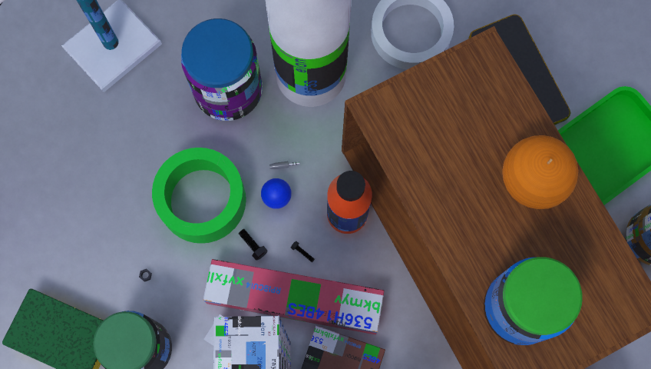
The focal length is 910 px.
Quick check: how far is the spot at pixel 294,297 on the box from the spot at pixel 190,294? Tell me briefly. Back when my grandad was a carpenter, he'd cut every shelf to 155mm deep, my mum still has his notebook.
Estimated: 129mm.
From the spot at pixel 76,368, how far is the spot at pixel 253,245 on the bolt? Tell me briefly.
Straight line: 241mm.
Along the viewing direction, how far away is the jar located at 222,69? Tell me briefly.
Approximately 997mm.
